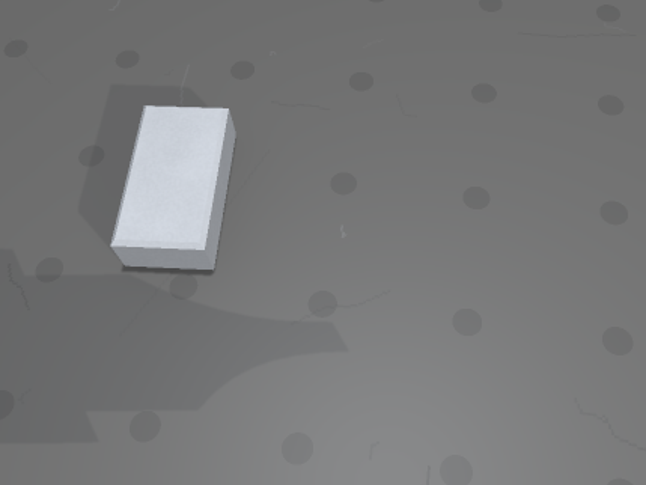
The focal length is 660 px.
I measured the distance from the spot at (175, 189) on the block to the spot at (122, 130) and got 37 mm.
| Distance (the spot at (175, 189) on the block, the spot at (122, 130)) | 37 mm |
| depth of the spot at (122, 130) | 186 mm |
